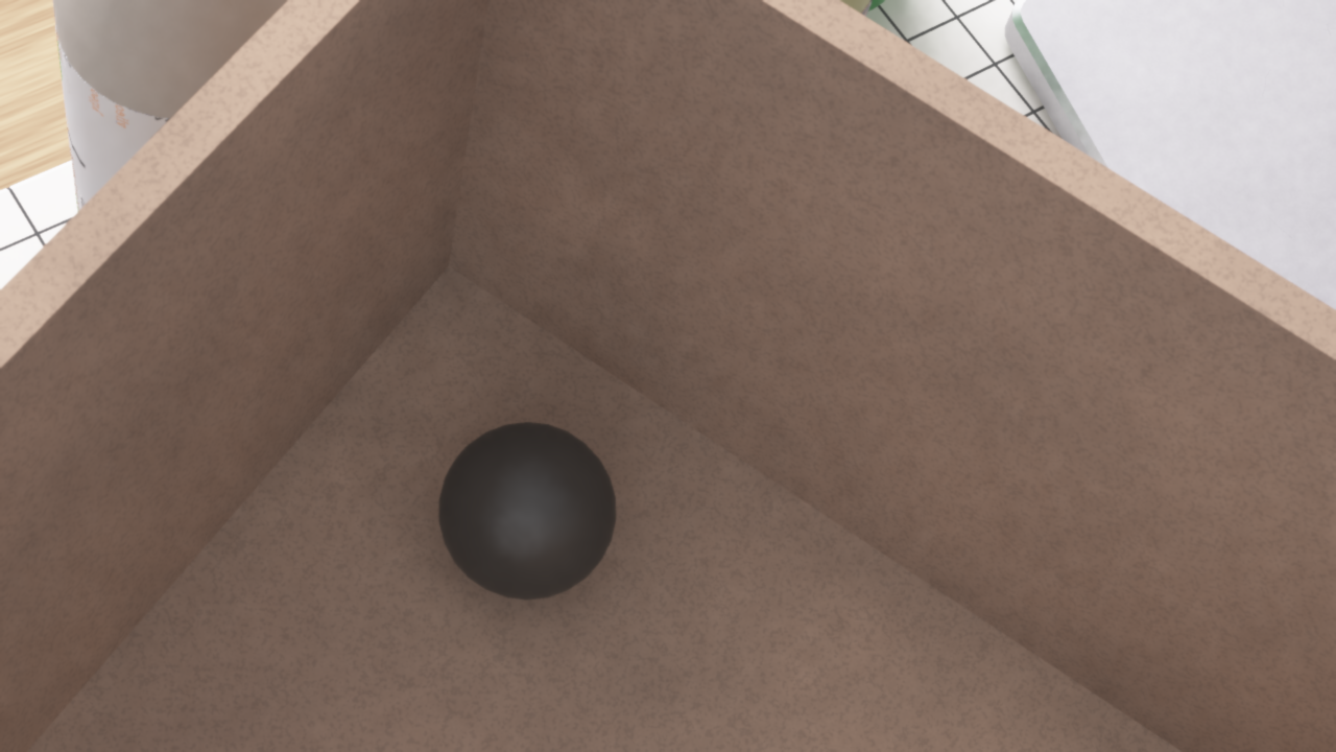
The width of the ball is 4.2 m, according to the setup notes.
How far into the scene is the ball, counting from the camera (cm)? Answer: approx. 53.5 cm
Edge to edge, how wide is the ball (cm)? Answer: That 4.2 m doesn't fit this picture. I'd estimate 4.2 cm.
